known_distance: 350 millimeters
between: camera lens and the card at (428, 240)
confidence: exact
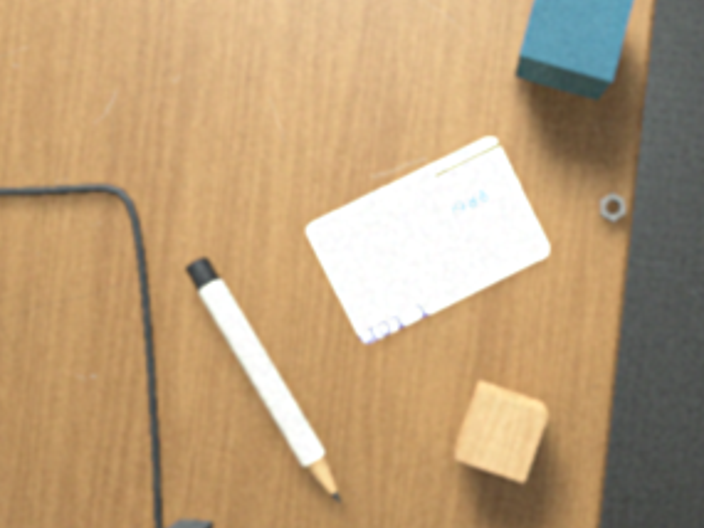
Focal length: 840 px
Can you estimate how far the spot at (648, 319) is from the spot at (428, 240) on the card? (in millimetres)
904 millimeters
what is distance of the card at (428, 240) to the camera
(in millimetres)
350 millimeters
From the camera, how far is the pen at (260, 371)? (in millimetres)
350 millimeters
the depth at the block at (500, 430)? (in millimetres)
318 millimeters
